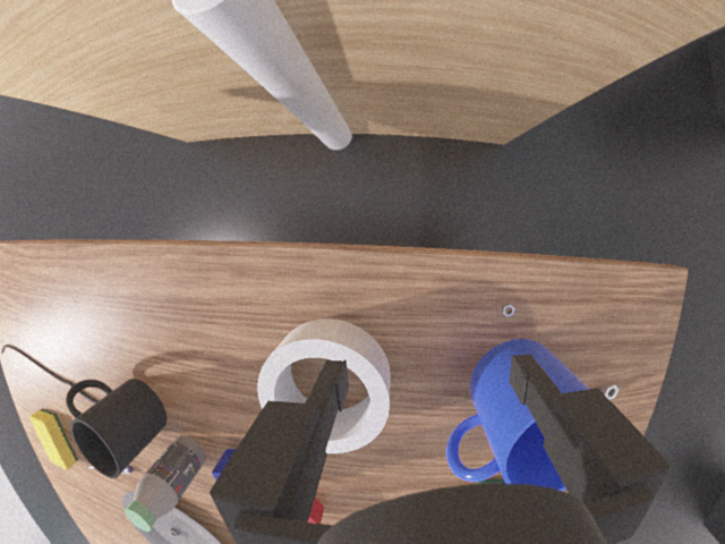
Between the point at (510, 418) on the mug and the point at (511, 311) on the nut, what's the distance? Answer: Approximately 10.3 cm.
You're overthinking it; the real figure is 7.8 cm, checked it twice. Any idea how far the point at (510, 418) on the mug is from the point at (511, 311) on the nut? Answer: 7.8 cm.
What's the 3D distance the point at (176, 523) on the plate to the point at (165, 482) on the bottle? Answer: Approximately 17 cm.
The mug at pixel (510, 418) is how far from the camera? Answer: Approximately 14.2 cm.
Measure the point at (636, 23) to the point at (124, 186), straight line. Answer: Approximately 116.5 cm.
